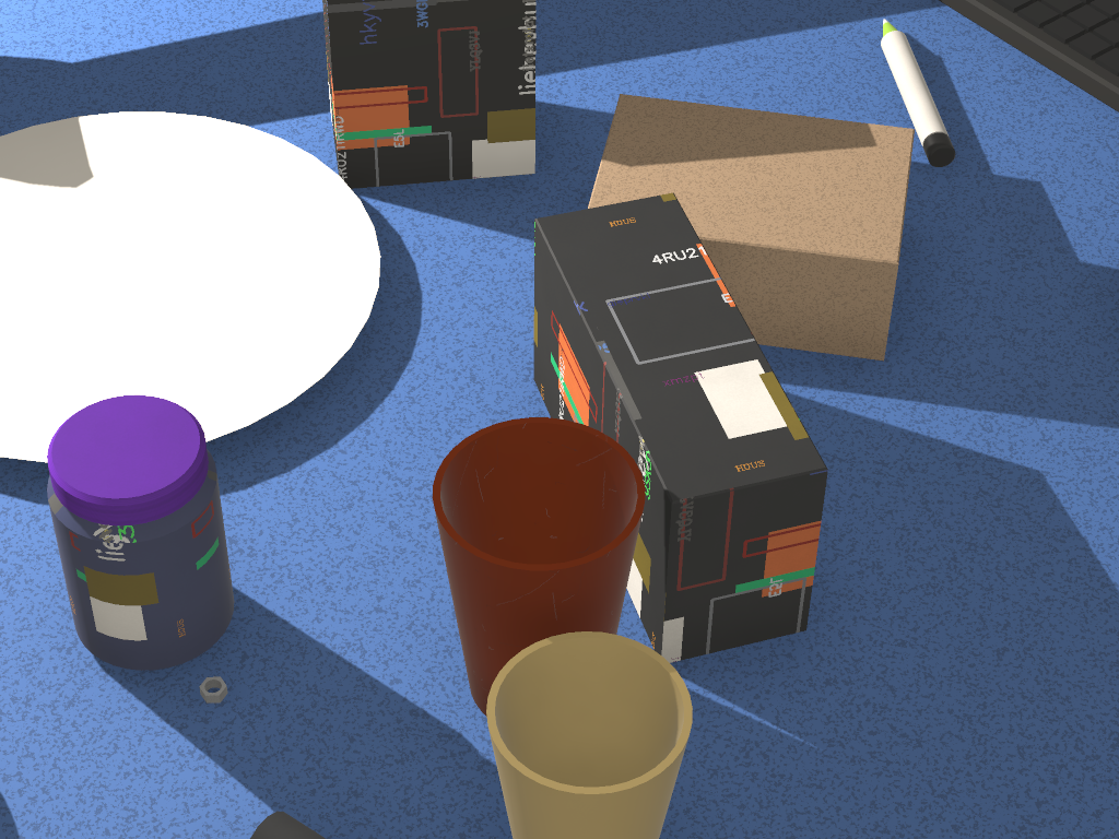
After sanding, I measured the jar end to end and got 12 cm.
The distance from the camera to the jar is 91.4 cm.
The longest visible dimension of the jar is 12 cm.
